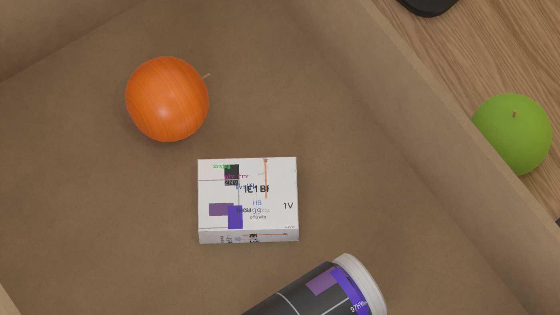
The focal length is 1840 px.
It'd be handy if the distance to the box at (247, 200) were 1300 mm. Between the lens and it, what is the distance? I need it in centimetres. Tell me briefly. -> I'd say 163 cm.
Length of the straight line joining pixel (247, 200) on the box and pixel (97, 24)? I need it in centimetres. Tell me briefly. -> 24 cm or so.
